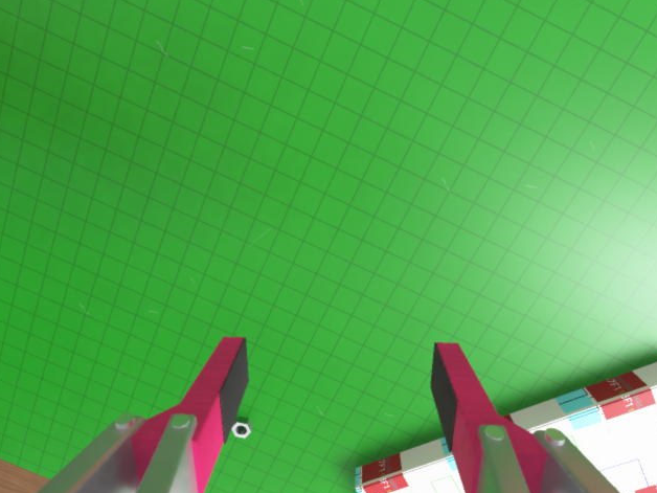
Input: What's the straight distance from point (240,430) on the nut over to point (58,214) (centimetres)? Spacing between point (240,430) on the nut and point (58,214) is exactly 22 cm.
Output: The vector from point (240,430) on the nut to point (58,214) has a length of 22 cm.
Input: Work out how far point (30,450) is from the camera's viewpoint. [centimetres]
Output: Along the camera's viewing axis, point (30,450) is 37.5 cm out.
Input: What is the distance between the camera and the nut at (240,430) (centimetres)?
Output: In camera coordinates, the nut at (240,430) has a depth of 34.8 cm.
